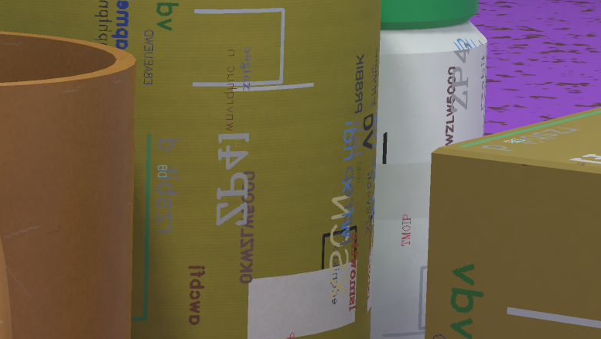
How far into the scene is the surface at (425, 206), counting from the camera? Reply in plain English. About 75.5 cm from the camera.
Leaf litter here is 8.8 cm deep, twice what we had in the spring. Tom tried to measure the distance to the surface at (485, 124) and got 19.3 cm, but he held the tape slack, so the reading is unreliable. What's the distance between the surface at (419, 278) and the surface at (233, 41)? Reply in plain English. About 23.7 cm.
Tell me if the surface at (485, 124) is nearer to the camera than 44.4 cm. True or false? False
